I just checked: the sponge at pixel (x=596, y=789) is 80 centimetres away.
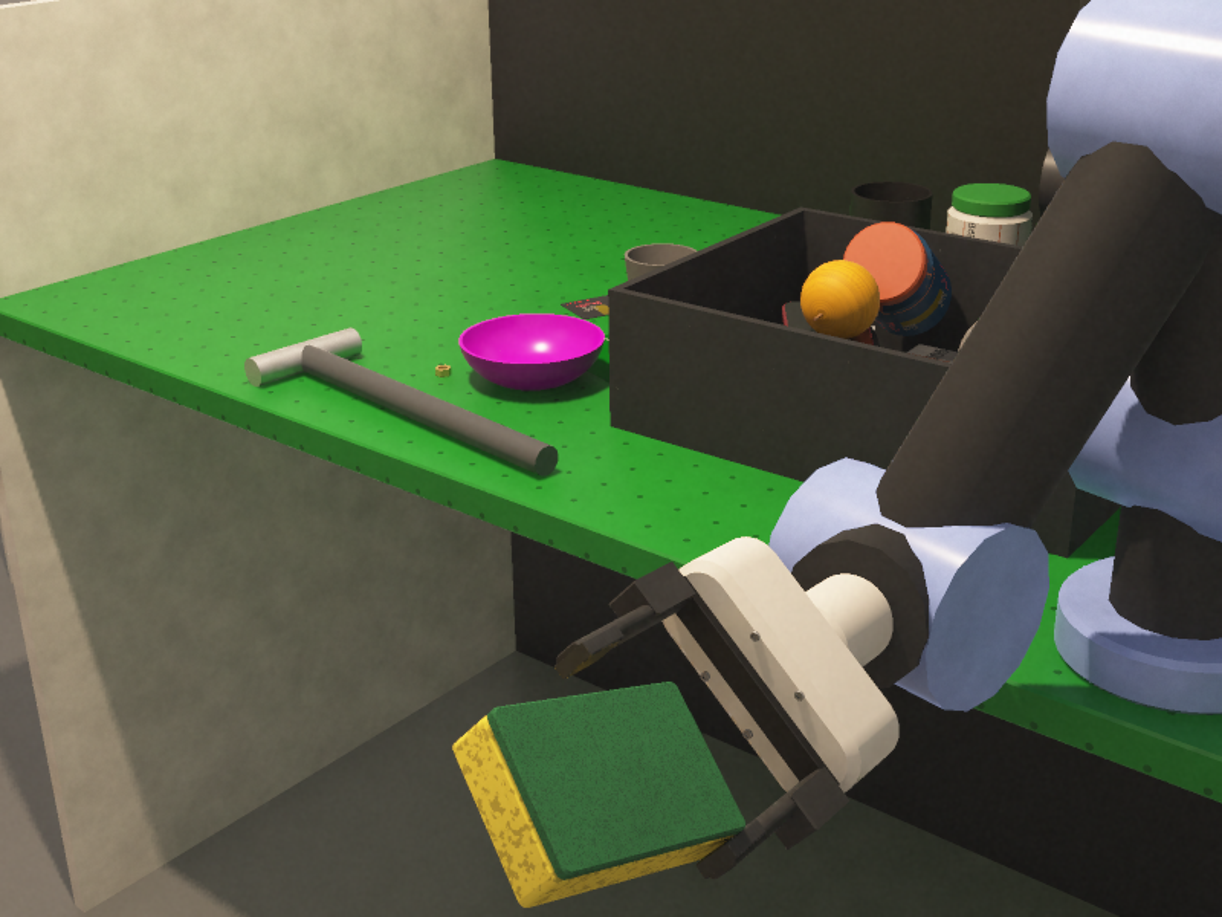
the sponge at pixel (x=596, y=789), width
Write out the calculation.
Distance from the camera ≈ 80.0 cm (as stated)
Endpoints: (573, 696), (626, 880)
Size in pixels = √((626 - 573)² + (880 - 696)²) = 191 px
Focal length ≈ 1580 px
Actual size = distance from the camera × size in pixels / focal length = 80.0 × 191 / 1580 = 9.7 cm
